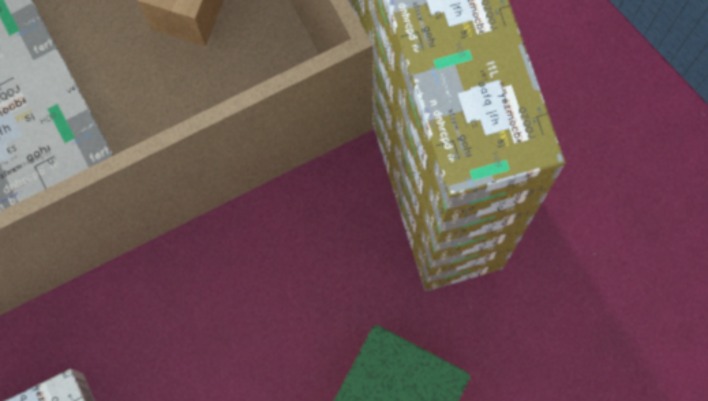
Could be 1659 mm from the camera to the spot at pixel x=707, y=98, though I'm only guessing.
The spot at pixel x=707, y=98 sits 1004 mm from the camera.
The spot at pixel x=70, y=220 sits 721 mm from the camera.
